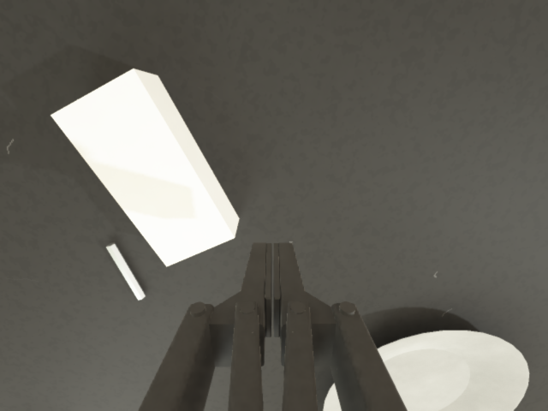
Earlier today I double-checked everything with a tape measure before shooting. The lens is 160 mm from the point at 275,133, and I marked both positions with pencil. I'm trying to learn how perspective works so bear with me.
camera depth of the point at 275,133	160 mm
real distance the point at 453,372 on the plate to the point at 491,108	261 mm
